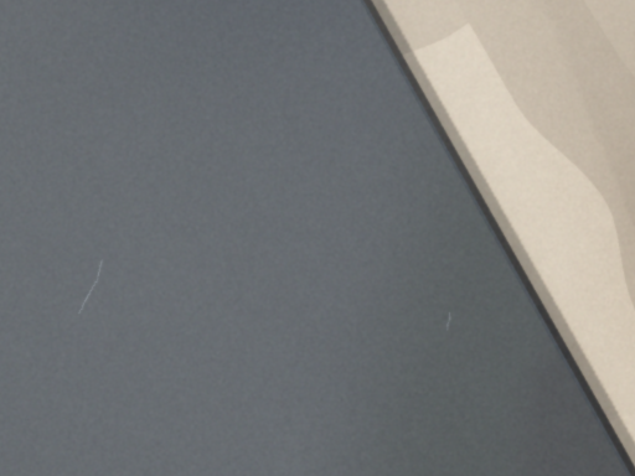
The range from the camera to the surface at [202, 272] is 22.1 cm.
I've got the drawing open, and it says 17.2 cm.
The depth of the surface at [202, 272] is 17.2 cm.
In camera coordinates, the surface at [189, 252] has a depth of 17.3 cm.
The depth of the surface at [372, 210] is 17.5 cm.
